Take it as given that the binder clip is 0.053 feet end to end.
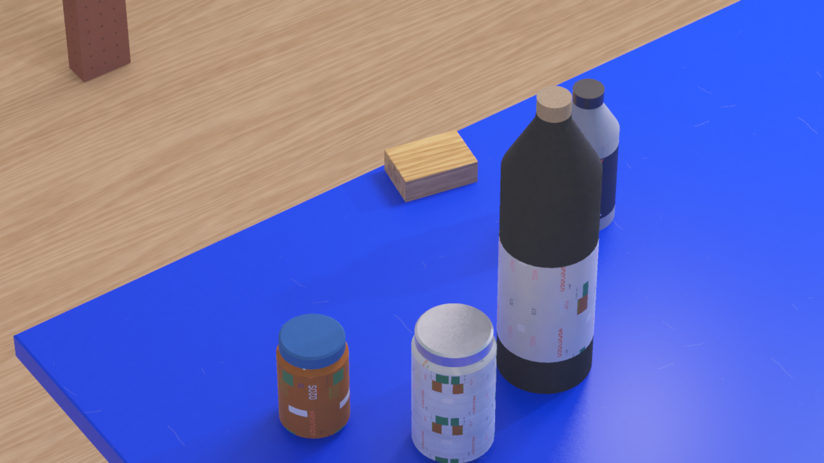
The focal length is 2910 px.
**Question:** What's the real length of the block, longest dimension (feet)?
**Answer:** It comes to about 0.3 feet.

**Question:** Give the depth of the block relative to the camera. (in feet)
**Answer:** That's 9.3 feet.

